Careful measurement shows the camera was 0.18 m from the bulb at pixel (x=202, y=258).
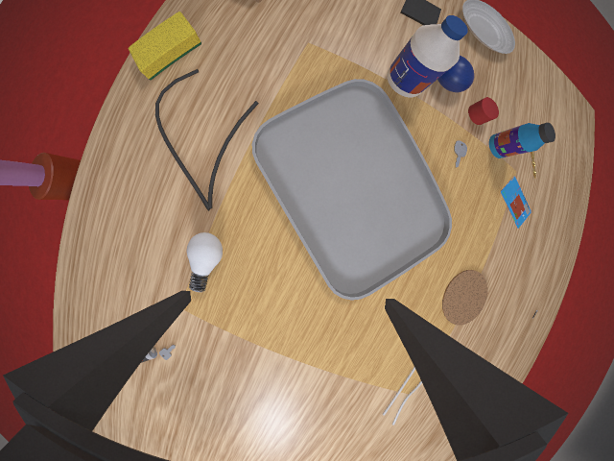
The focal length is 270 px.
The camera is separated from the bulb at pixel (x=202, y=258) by 0.18 m.
